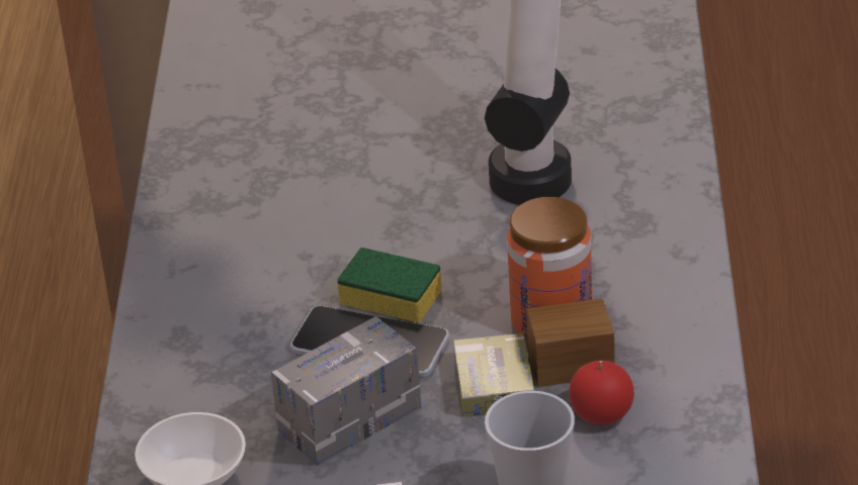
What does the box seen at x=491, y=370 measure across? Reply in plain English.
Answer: Measured across, the box seen at x=491, y=370 comes to 0.07 m.
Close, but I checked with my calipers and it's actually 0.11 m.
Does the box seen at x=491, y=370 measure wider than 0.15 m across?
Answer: Nope.
